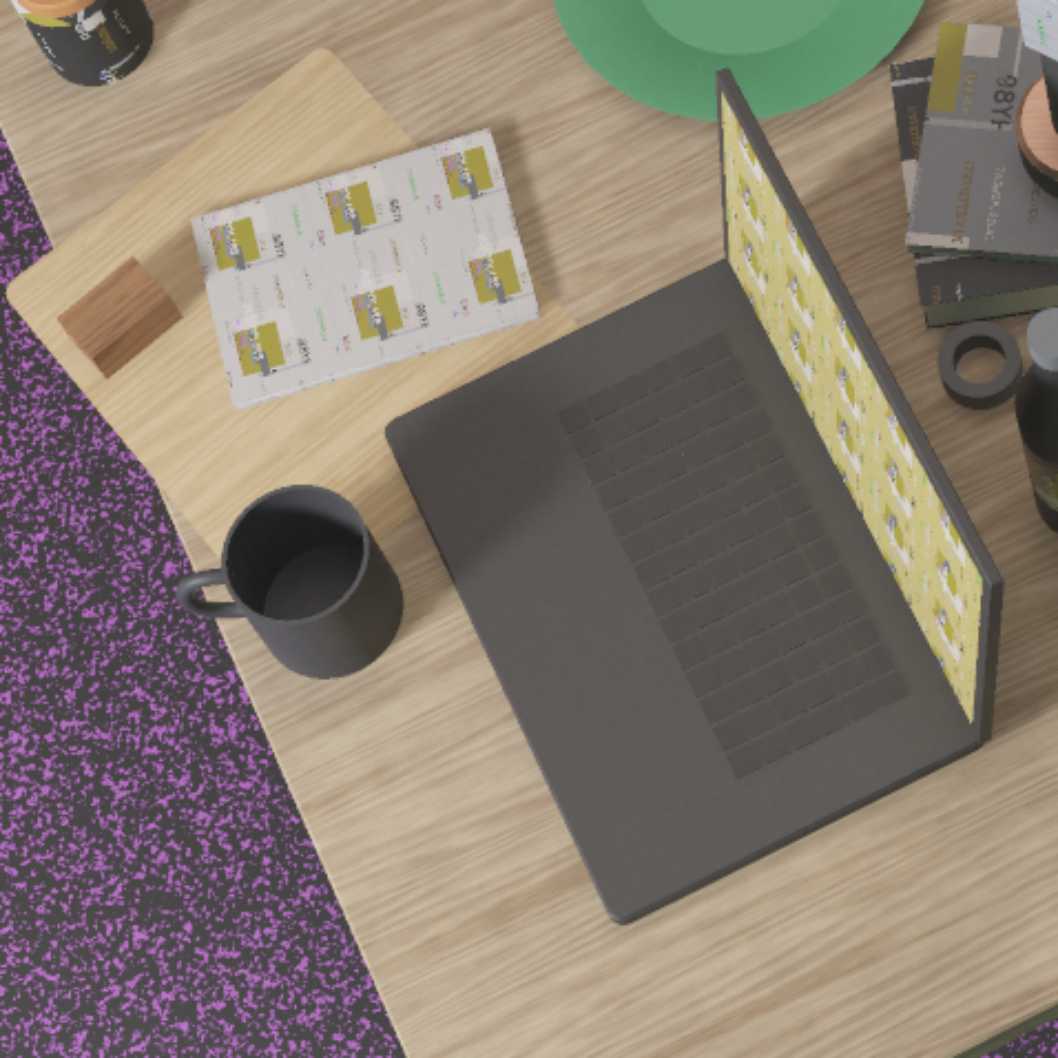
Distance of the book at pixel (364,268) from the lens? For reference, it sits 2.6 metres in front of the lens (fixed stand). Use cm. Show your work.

Distance from the camera = 260.0 cm (as stated)
No estimate is needed, so the answer is 260.0 cm.
